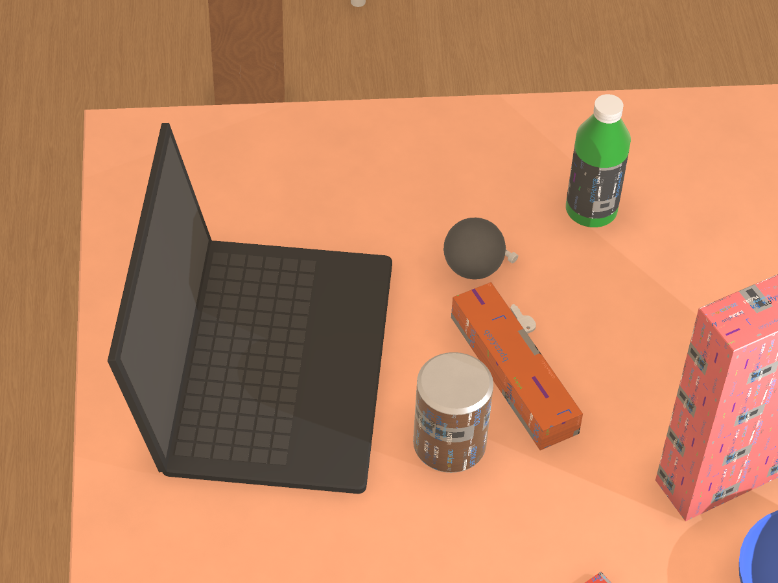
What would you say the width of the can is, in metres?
0.07 m
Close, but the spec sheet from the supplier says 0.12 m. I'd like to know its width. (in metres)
0.12 m
